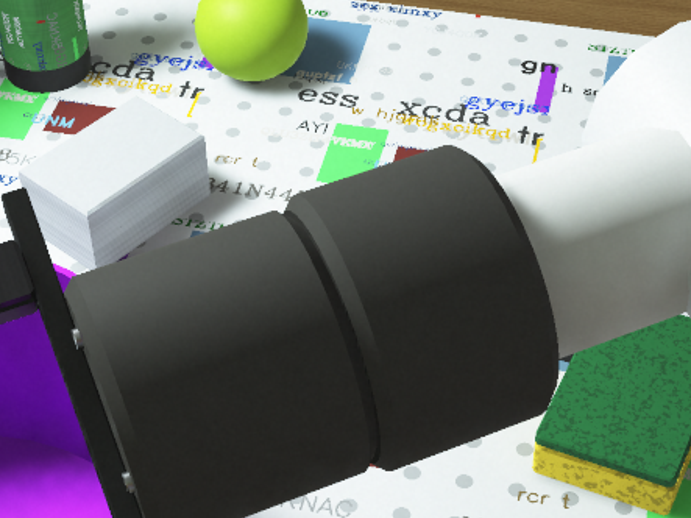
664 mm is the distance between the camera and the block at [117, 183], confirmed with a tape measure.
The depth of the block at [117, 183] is 664 mm.
